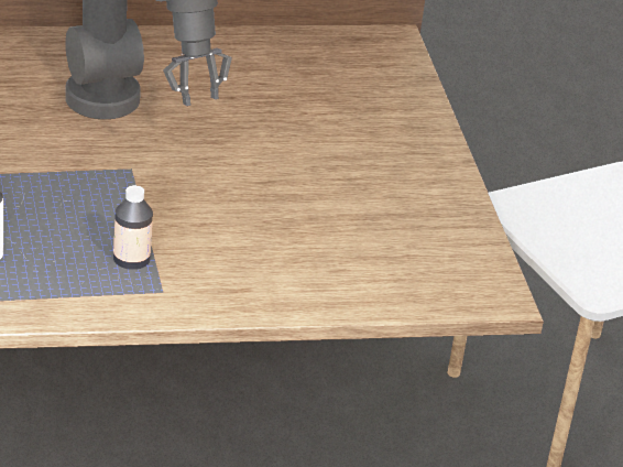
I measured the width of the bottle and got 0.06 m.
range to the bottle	3.2 m.
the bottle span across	0.06 m.
